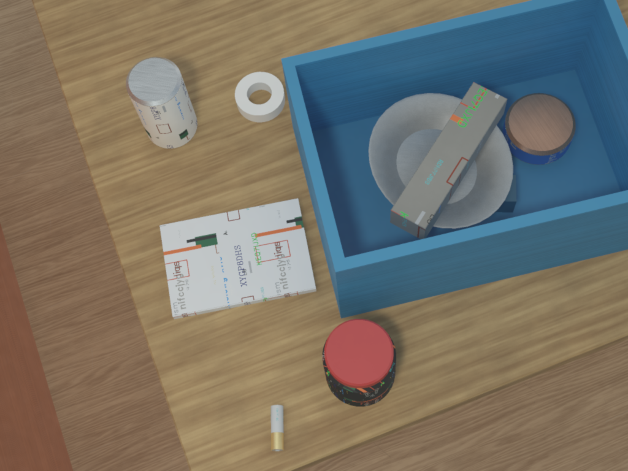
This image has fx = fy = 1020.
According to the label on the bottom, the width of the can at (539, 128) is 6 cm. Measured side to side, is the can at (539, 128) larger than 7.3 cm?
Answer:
No
